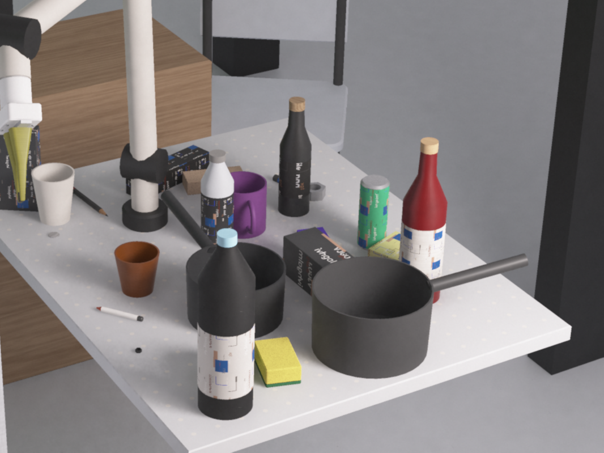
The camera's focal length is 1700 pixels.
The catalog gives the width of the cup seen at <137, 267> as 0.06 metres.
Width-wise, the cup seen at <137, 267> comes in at 0.06 metres.
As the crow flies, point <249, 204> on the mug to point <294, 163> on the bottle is 0.12 metres.
